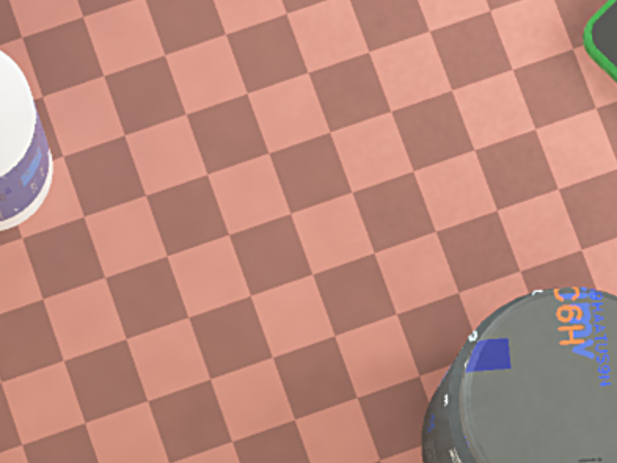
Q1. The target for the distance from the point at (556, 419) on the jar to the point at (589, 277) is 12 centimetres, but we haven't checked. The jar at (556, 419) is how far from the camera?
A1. 72.7 centimetres

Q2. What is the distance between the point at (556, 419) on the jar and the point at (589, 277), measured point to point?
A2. 15.1 centimetres

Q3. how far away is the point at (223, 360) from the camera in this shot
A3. 86.3 centimetres

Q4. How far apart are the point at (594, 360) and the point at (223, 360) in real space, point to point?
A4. 17 centimetres

